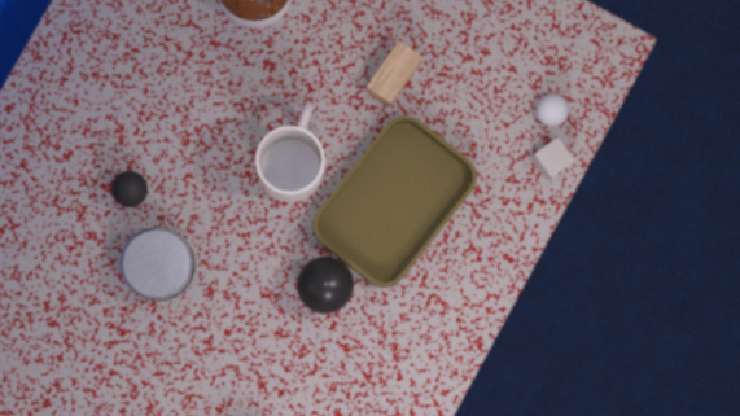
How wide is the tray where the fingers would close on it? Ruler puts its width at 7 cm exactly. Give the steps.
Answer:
True size ≈ 7.0 cm, as given
There's nothing to calculate: the width is 7.0 cm.
